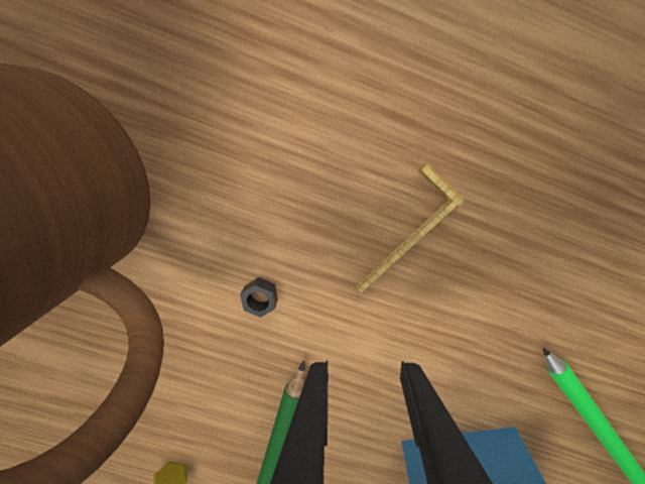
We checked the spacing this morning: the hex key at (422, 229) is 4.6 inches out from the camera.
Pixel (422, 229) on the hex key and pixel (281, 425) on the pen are 4.3 inches apart.
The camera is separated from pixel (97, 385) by 6.2 inches.
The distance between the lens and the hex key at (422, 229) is 4.6 inches.
